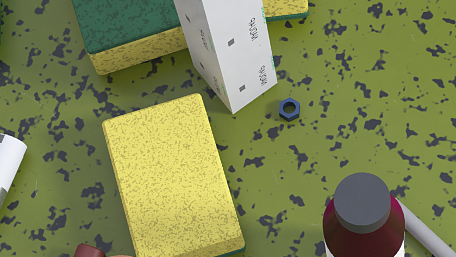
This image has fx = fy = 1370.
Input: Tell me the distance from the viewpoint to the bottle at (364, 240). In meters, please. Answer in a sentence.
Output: The bottle at (364, 240) has a depth from the camera of 0.739 metres.
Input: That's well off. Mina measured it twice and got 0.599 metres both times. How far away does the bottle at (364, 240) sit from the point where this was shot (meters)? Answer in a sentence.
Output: The distance from the camera to the bottle at (364, 240) is 0.599 metres.
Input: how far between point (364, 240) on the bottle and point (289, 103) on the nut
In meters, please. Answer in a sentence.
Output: The segment joining point (364, 240) on the bottle and point (289, 103) on the nut has a length of 0.138 metres.
